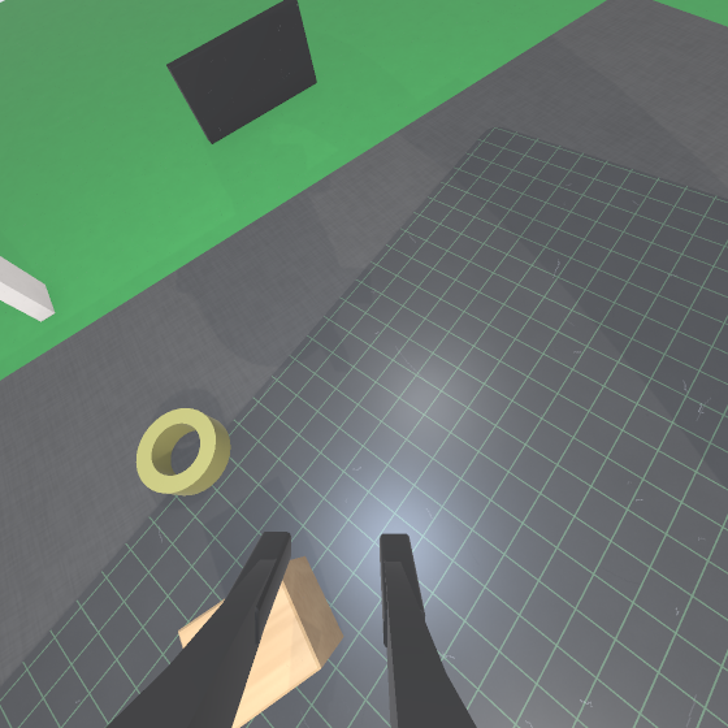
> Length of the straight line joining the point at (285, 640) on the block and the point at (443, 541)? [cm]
9.2 centimetres.
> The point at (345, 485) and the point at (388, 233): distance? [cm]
19.6 centimetres.
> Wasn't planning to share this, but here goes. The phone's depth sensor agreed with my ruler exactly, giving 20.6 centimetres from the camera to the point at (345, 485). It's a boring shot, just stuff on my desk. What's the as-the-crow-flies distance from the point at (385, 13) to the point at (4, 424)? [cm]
227.3 centimetres.
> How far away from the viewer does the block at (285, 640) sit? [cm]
14.3 centimetres.
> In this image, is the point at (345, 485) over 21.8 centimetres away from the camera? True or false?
False.
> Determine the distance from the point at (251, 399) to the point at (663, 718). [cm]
24.5 centimetres.
